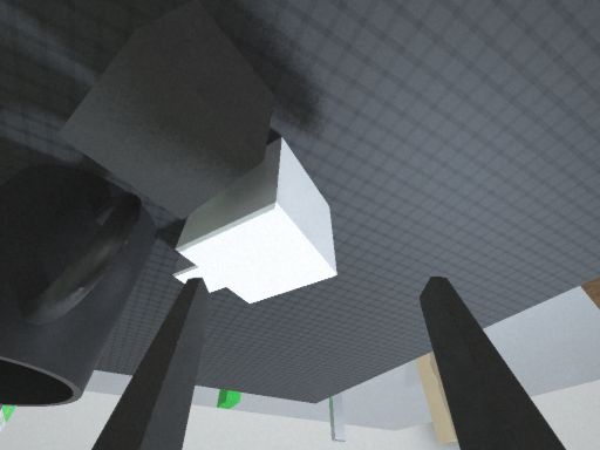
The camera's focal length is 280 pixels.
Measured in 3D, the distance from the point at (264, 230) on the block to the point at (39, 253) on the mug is 3.5 inches.
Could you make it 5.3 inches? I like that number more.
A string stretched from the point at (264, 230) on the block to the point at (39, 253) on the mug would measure 3.5 inches.
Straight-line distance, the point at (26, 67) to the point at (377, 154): 5.9 inches.
